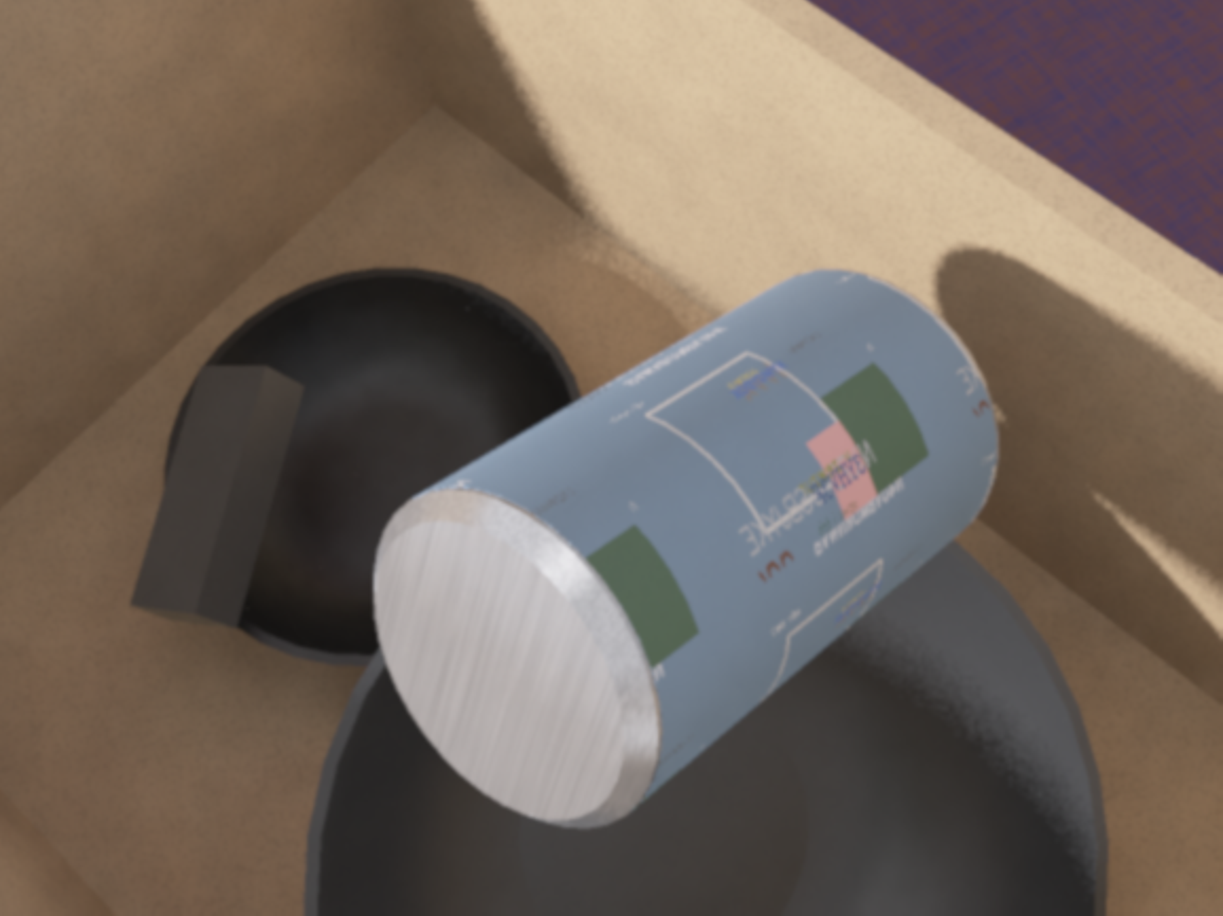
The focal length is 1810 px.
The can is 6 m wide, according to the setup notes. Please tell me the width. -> That 6 m doesn't fit this picture. I'd estimate 6 centimeters.
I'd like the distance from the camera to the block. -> 48 centimeters.
